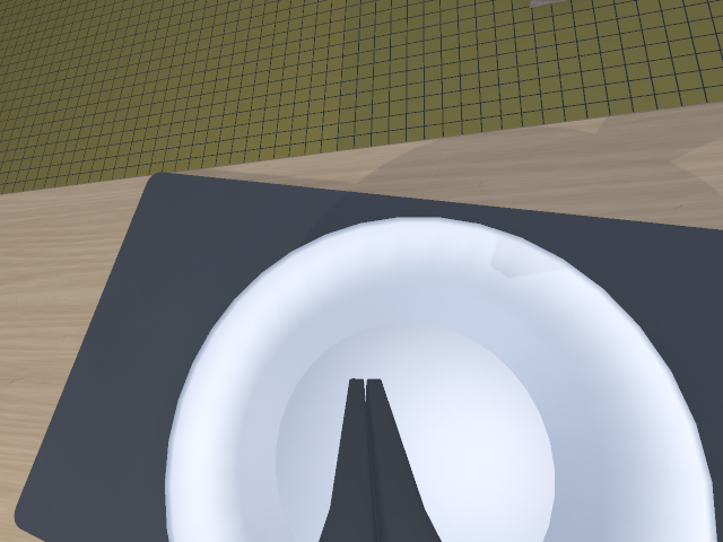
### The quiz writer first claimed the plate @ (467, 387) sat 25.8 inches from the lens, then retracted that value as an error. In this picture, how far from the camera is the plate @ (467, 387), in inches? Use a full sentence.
The plate @ (467, 387) sits 7.9 inches from the camera.

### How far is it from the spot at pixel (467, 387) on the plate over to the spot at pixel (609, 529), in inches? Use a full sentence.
In the real scene, the spot at pixel (467, 387) on the plate and the spot at pixel (609, 529) are separated by 2.5 inches, point to point.

